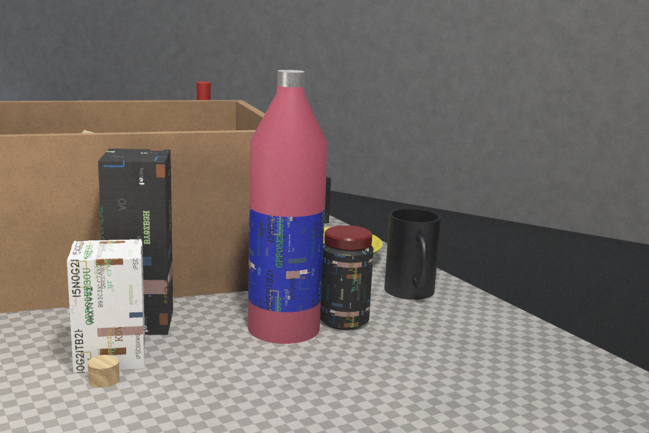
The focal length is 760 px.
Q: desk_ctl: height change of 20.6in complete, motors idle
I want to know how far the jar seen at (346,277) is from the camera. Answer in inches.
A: 35.6in.
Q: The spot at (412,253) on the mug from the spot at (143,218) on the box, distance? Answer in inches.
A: They're about 14.3in apart.
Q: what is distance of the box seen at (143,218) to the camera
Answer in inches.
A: 33.5in from the camera.
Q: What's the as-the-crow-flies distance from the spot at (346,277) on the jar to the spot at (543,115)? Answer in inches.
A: Roughly 123.4in in a straight line.
